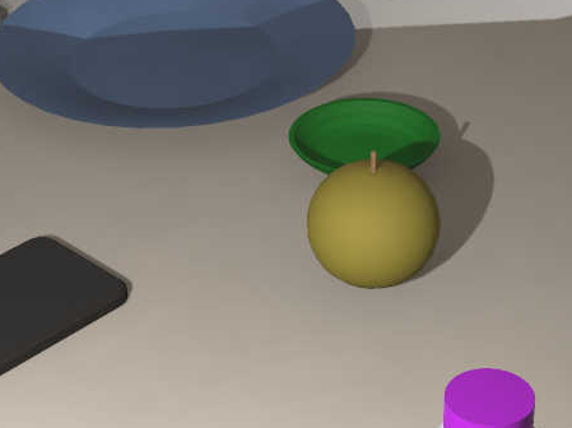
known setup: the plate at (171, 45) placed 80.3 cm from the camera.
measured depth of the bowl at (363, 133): 72.5 cm
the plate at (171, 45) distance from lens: 80.3 cm
